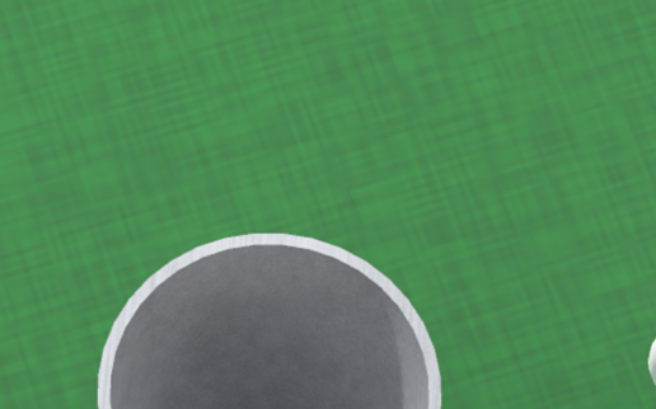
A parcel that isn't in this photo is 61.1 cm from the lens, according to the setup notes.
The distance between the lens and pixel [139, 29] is 107.6 cm.
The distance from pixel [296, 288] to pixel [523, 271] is 10 cm.
